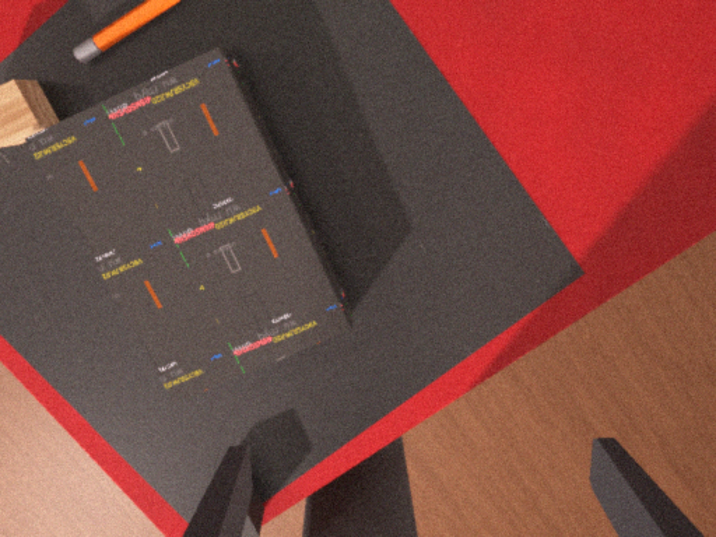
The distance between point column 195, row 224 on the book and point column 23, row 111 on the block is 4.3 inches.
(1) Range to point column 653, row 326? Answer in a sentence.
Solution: The camera is 50.3 inches from point column 653, row 326.
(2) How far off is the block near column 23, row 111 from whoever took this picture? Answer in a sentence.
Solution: The camera is 14 inches from the block near column 23, row 111.
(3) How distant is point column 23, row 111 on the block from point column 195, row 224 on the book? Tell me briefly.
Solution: 4.3 inches
